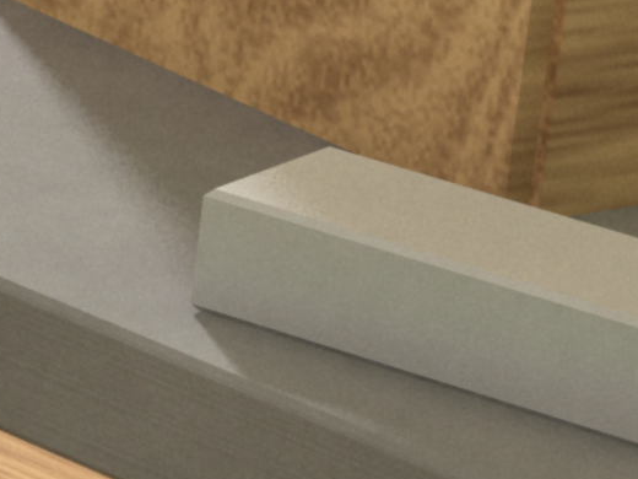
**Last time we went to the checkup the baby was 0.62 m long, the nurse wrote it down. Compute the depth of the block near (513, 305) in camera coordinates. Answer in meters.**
It's about 1.36 m away.

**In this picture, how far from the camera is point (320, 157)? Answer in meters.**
Around 1.41 m.

